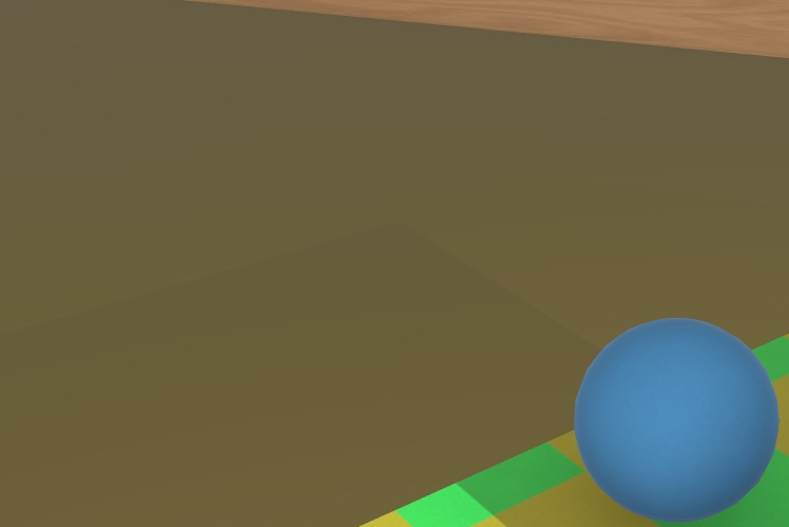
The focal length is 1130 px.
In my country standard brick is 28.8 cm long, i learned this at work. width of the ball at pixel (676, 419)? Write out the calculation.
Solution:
Depth ≈ 23.0 cm
Edge pixels: (604, 348), (748, 491)
Size in pixels = √((748 - 604)² + (491 - 348)²) = 203 px
Real size = depth × size in pixels / focal length = 23.0 × 203 / 1130 = 4.1 cm
